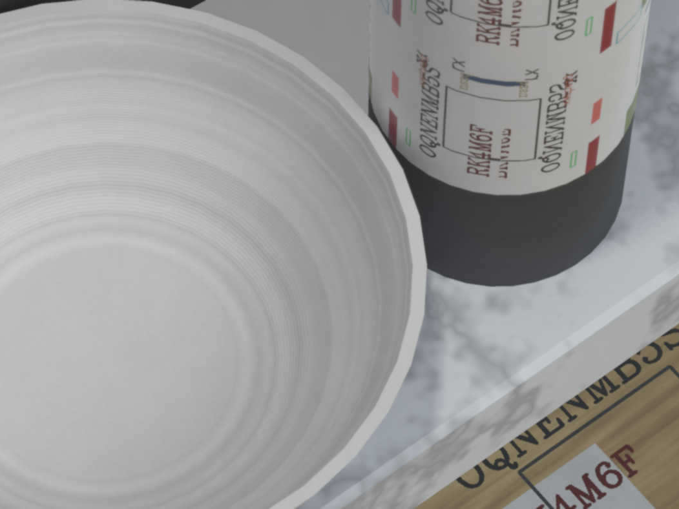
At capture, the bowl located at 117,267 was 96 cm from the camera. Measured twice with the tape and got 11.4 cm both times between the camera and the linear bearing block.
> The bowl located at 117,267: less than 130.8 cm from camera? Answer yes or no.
Yes.
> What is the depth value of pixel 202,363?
94.5 cm.
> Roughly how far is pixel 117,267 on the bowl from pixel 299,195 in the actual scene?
5.5 cm.
